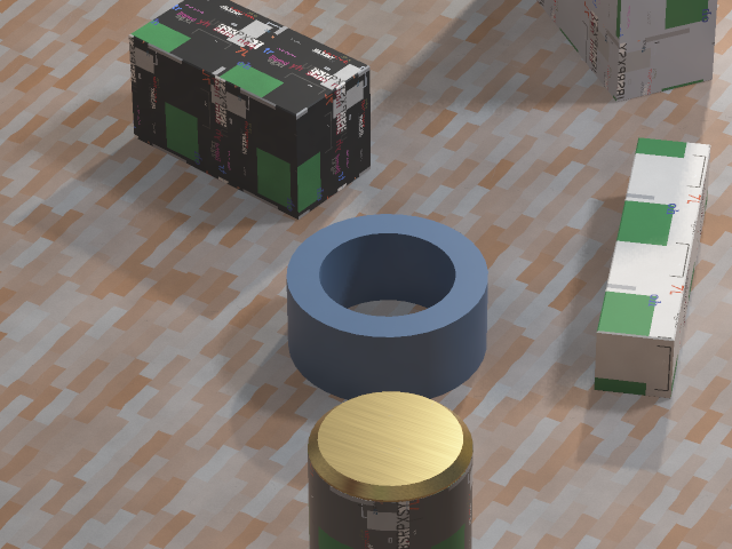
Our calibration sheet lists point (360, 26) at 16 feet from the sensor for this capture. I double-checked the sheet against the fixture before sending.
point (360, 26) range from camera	16 feet
